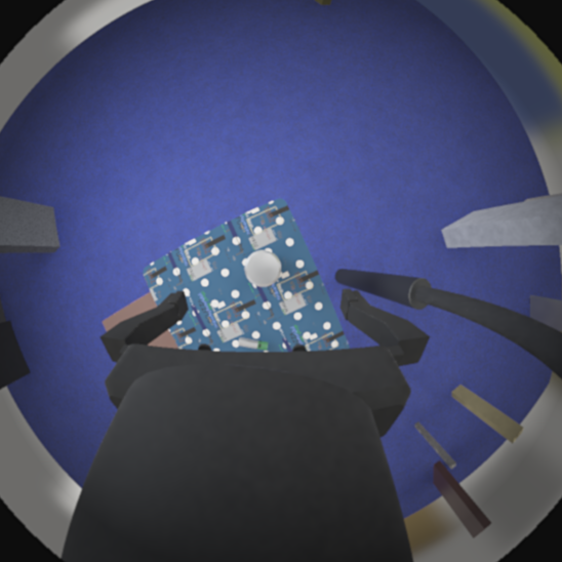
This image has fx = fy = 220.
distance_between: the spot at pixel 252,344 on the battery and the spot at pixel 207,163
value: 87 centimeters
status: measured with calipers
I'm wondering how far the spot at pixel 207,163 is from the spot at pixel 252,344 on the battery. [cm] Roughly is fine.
87 centimeters
